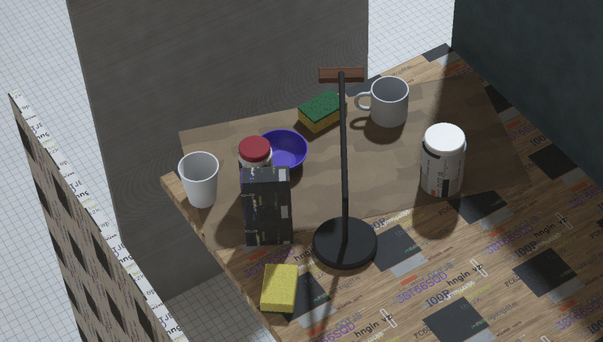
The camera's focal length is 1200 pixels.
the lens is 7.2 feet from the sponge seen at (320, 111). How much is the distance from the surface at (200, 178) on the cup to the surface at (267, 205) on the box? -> around 0.7 feet
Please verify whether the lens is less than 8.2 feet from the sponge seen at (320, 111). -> yep
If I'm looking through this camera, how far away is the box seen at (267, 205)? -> around 6.4 feet
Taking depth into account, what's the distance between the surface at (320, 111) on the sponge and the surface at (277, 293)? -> around 1.3 feet
